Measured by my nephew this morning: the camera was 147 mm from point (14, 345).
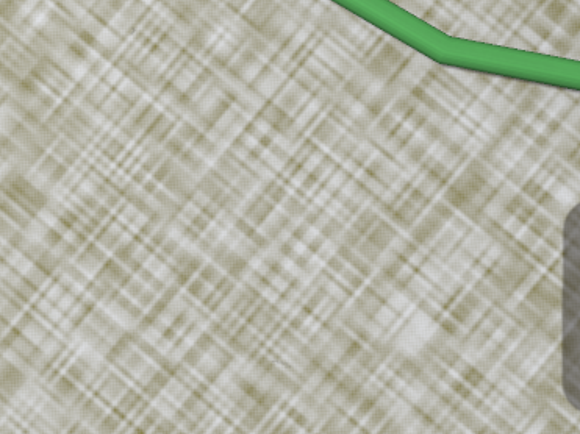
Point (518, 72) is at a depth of 141 mm.
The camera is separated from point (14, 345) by 147 mm.
